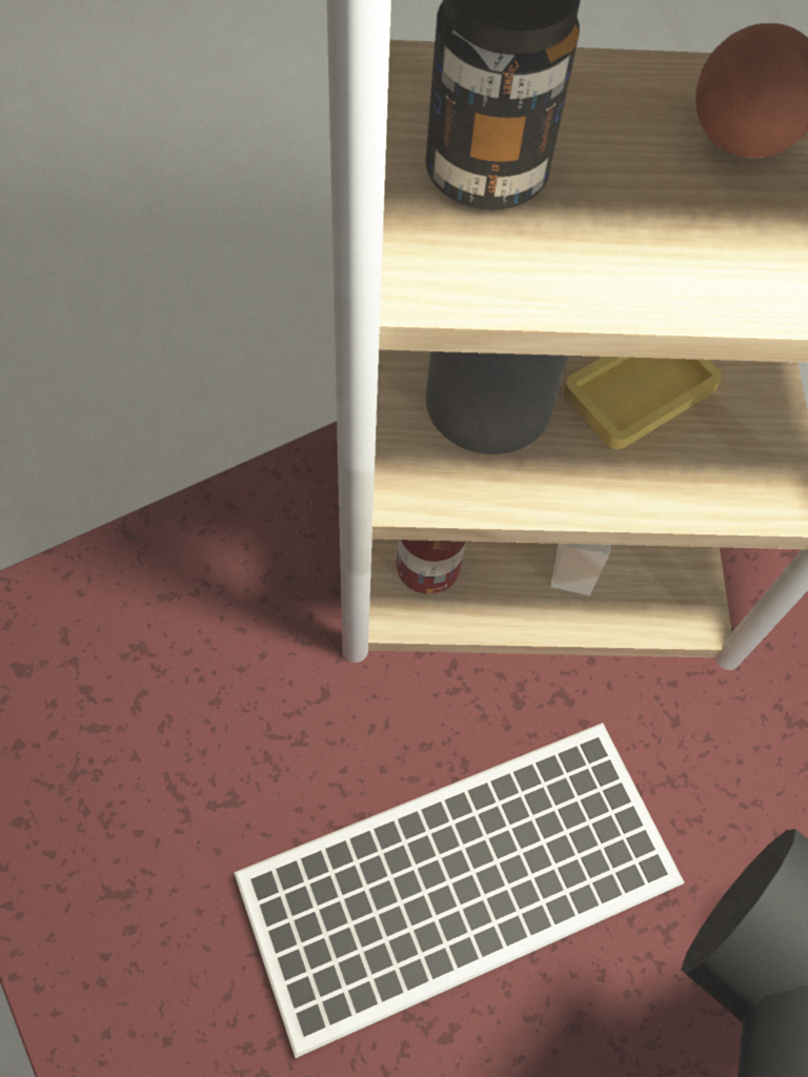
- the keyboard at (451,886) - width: 128 mm
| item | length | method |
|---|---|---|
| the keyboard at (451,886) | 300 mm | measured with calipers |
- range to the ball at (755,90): 503 mm
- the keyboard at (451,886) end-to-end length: 300 mm
